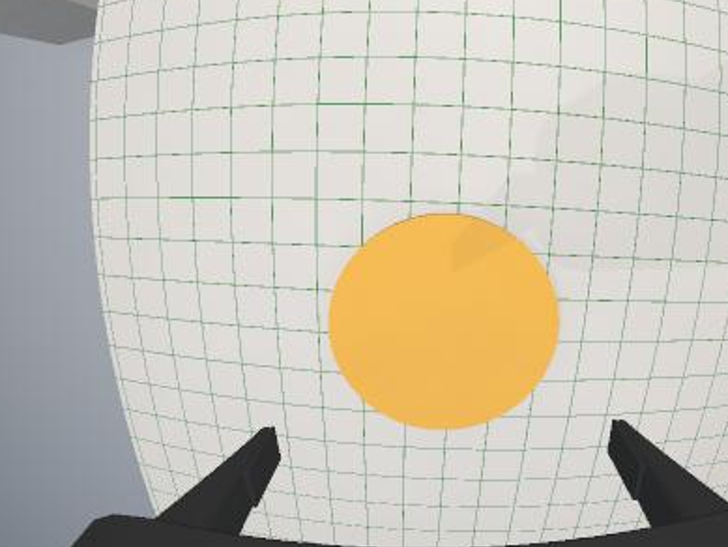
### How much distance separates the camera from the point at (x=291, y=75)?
18.3cm

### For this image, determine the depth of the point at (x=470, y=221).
18.3cm

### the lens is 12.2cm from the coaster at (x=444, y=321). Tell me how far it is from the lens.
12.2cm

